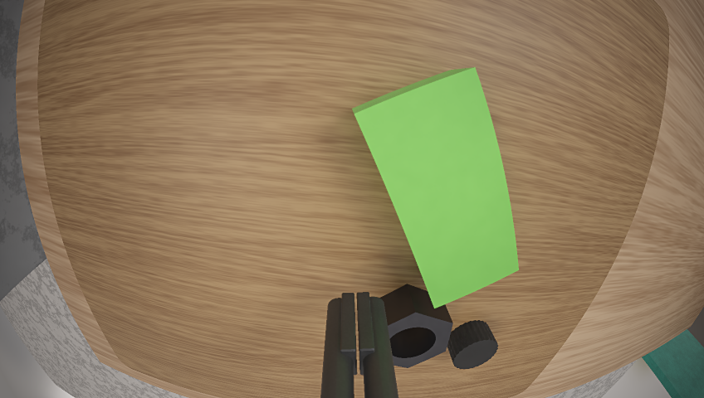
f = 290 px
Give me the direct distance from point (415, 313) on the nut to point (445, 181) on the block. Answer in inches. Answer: 2.4 inches
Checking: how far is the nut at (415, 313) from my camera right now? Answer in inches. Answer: 4.5 inches
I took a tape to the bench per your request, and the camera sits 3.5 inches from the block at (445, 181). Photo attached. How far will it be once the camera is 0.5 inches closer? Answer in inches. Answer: 3 inches
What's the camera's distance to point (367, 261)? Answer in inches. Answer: 4.9 inches
